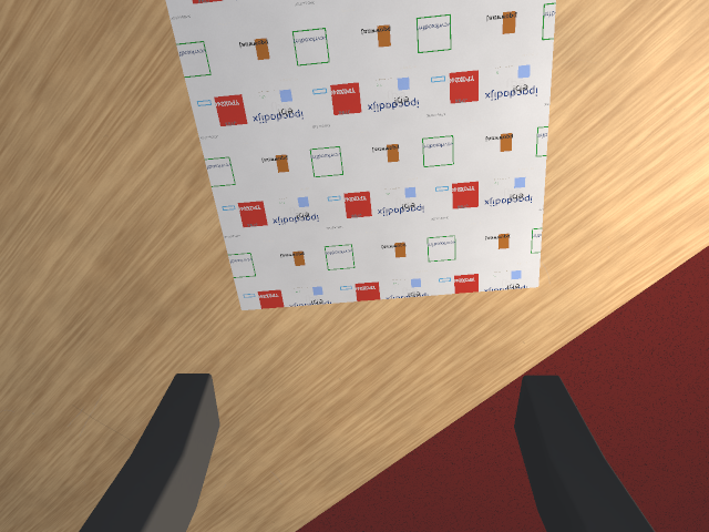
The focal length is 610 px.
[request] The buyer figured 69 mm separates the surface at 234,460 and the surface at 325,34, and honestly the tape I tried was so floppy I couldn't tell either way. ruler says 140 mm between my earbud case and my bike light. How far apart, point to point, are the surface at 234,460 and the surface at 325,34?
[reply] 355 mm
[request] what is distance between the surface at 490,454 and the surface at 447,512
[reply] 238 mm
